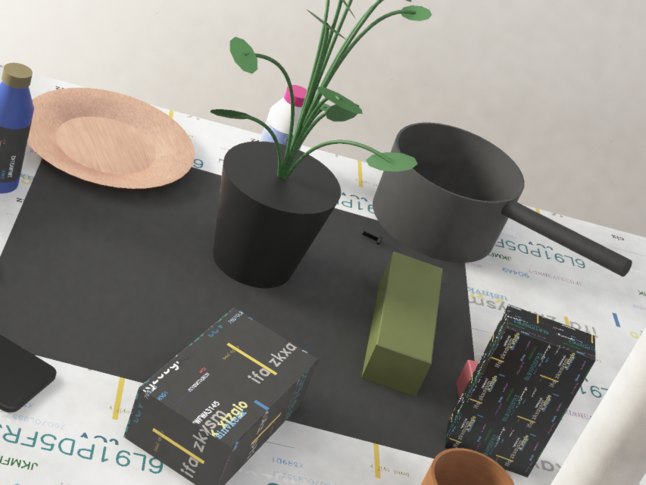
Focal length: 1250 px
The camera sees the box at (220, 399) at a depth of 112.3 cm.
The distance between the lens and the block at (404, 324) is 132.4 cm.
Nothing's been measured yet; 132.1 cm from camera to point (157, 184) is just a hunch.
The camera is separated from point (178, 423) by 109.9 cm.
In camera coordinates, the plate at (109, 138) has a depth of 151.8 cm.
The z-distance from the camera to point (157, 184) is 144.8 cm.
